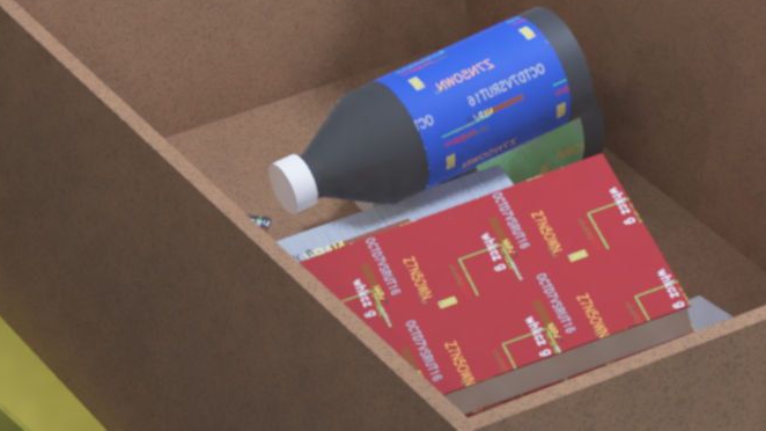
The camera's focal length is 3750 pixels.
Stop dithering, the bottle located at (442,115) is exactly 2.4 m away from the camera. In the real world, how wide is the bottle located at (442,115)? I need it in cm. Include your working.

Distance from the camera: about 240.0 cm (from the question)
Endpoints: (403, 67), (453, 176)
Span in the image = sqrt((453 - 403)^2 + (176 - 67)^2) = 120 px
Real span = distance from the camera * span in the image / focal length = 240.0 * 120 / 3750 = 7.7 cm
